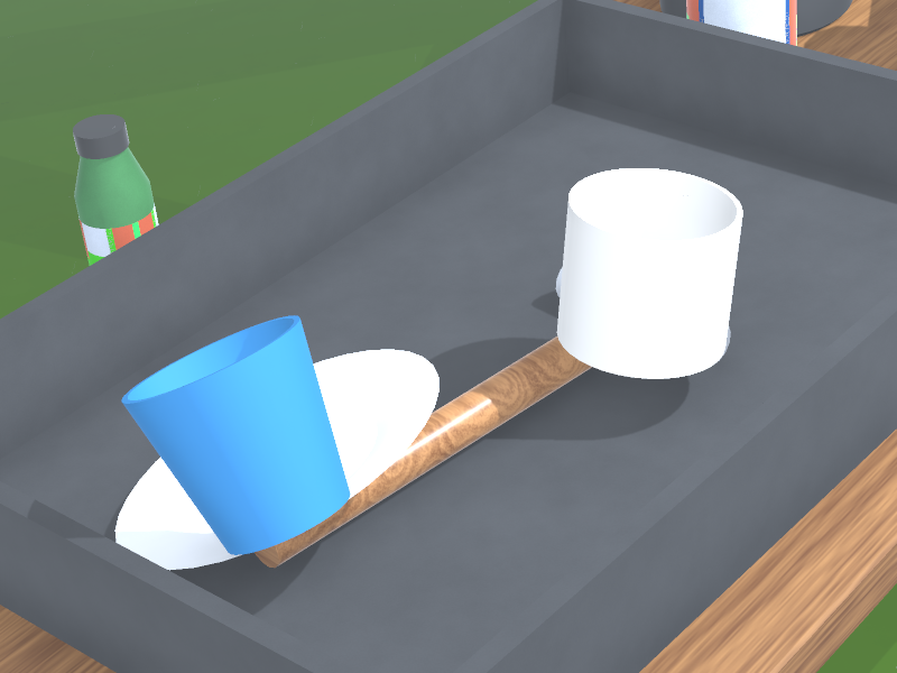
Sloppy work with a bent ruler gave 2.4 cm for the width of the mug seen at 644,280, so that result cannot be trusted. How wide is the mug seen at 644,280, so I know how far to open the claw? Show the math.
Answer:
Distance: about 109.1 cm
Opposite edges: (563, 265), (733, 281)
Span in pixels = sqrt((733 - 563)^2 + (281 - 265)^2) = 171 px
Focal length: about 2090 px
Real span = distance * span in pixels / focal length = 109.1 * 171 / 2090 = 8.9 cm
